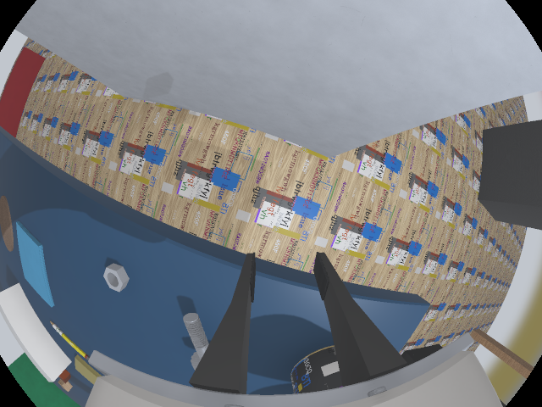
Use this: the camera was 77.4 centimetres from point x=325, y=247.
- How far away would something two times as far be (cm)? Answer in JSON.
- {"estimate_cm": 154.8}
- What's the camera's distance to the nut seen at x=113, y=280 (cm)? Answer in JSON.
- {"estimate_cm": 11.2}
